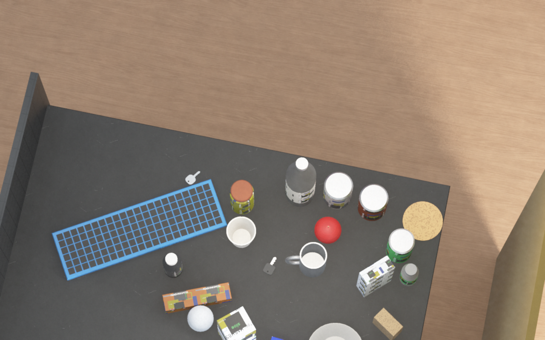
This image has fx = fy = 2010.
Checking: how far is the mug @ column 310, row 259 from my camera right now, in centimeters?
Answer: Around 518 cm.
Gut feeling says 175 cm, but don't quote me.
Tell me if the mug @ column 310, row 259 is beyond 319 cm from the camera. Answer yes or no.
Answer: Yes.
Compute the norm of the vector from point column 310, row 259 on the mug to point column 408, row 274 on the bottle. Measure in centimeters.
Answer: Around 27 cm.
